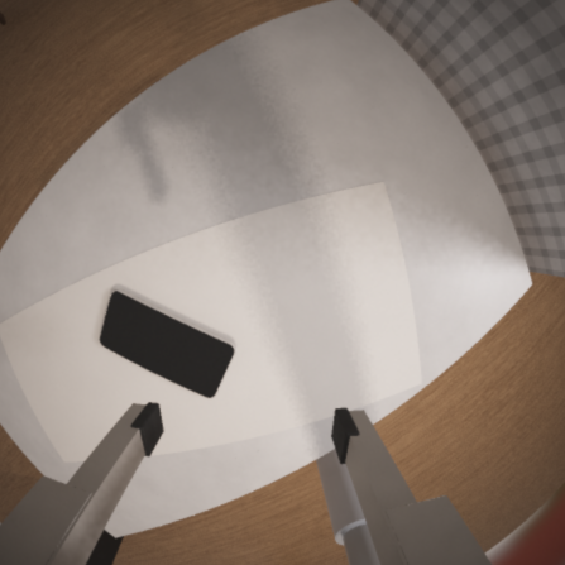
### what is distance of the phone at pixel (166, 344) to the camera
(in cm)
27.9

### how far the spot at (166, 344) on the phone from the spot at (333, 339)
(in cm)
18.2

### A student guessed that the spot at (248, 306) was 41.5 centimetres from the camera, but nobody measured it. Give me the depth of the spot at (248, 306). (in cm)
28.9

